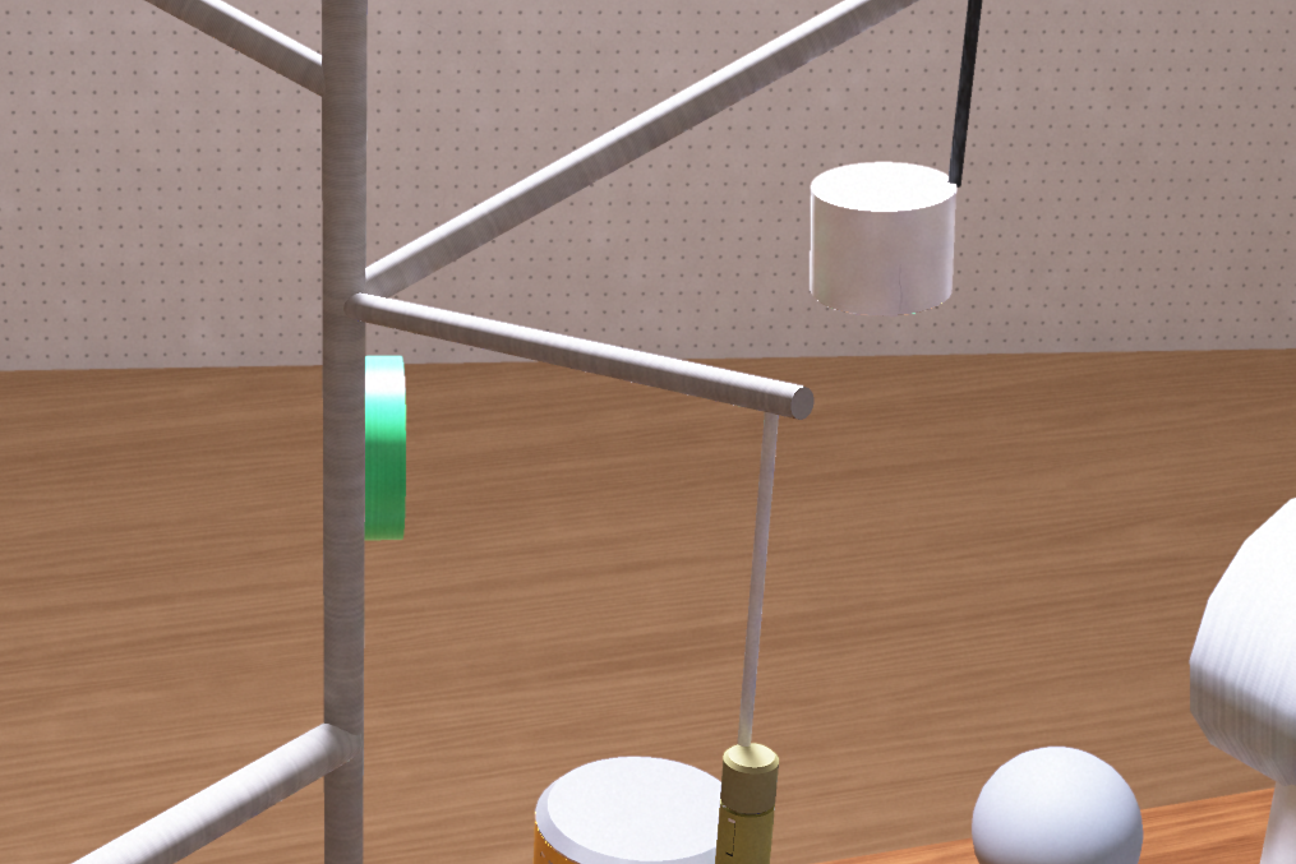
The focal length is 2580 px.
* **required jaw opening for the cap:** 1.4 inches
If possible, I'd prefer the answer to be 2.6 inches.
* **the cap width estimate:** 1.4 inches
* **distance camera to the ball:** 39 inches
